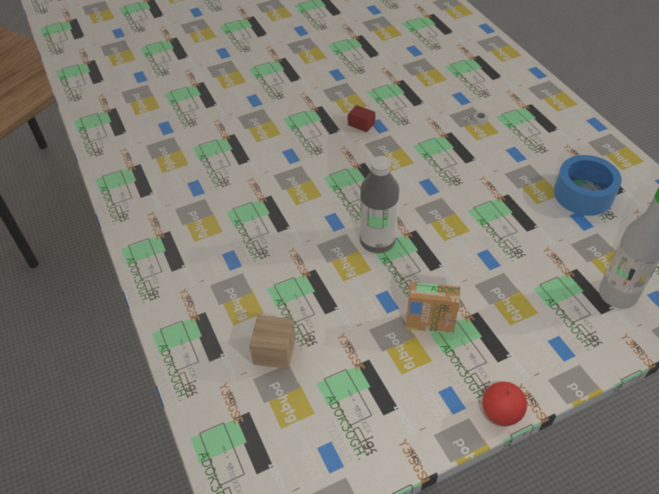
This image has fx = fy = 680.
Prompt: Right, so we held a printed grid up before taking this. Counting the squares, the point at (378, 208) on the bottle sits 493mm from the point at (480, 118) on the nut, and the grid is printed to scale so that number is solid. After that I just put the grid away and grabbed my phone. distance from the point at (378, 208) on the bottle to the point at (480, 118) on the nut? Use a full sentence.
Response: Going straight from the point at (378, 208) on the bottle to the point at (480, 118) on the nut covers 493mm.

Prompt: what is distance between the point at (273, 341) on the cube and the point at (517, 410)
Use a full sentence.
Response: Measured point to point, the point at (273, 341) on the cube and the point at (517, 410) are 402mm apart.

